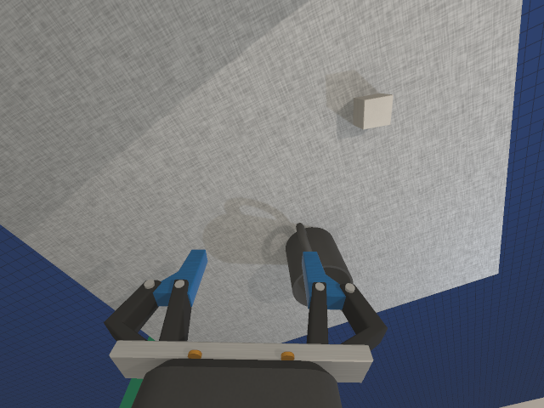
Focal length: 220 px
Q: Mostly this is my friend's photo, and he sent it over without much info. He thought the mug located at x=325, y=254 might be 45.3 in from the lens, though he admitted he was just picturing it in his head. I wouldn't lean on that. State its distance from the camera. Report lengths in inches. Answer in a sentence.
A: The range from the camera to the mug located at x=325, y=254 is 11 in.
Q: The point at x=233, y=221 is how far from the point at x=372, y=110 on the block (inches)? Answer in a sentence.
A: A straight line from the point at x=372, y=110 on the block to the point at x=233, y=221 would be 8.6 in long.
